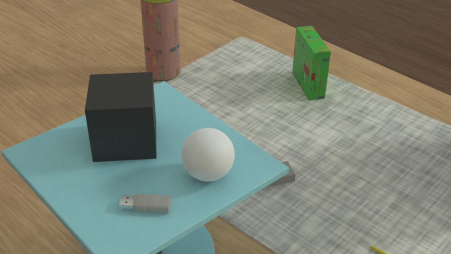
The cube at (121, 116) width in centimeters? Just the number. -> 6
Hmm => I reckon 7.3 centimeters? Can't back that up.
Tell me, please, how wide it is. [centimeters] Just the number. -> 6
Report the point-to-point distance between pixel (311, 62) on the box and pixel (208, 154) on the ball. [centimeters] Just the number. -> 38.1
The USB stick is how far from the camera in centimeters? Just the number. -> 50.6
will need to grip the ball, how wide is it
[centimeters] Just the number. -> 4.6
